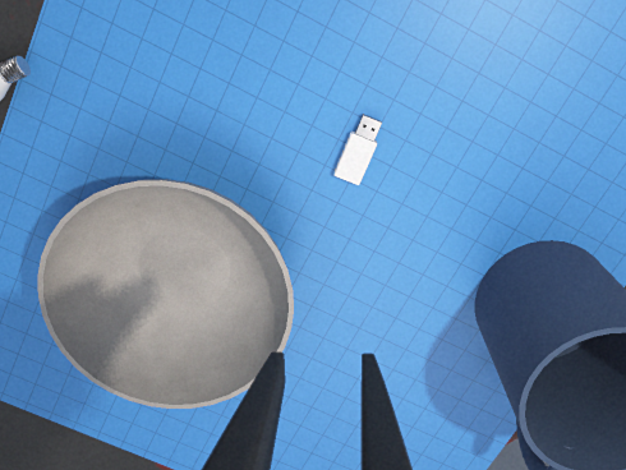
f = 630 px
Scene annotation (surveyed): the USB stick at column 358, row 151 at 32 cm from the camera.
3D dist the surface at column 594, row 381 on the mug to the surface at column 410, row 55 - 19.8 cm
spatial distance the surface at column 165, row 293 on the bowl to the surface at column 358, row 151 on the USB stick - 13.6 cm
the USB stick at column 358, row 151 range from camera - 32 cm
